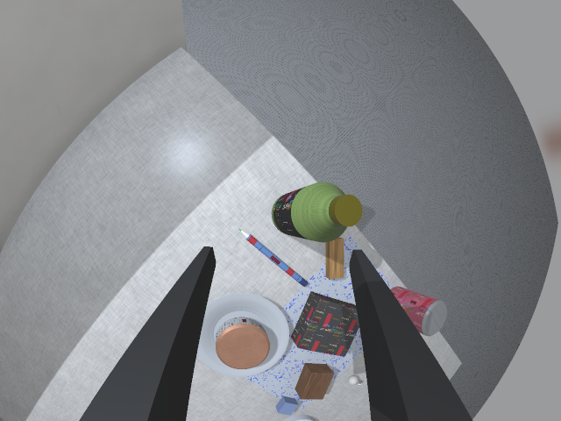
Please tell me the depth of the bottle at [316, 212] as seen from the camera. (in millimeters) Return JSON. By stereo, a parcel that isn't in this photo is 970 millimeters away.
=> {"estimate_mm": 245}
